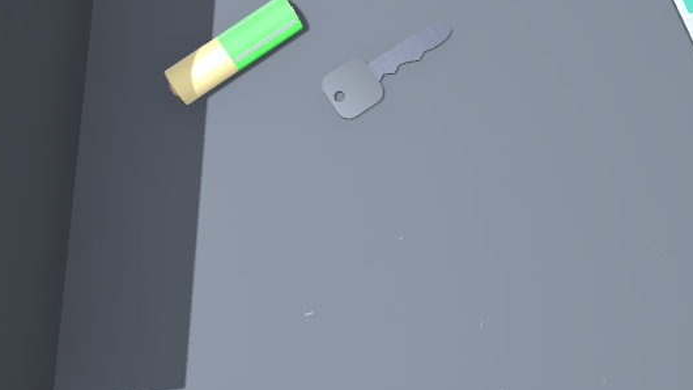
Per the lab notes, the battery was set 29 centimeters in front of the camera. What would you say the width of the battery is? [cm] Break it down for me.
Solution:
Distance ≈ 29.0 cm (from the question)
Edge pixels: (222, 34), (243, 66)
Size in pixels = sqrt((243 - 222)^2 + (66 - 34)^2) = 38 px
Focal length ≈ 840 px
Real size = distance * size in pixels / focal length = 29.0 * 38 / 840 = 1.3 cm
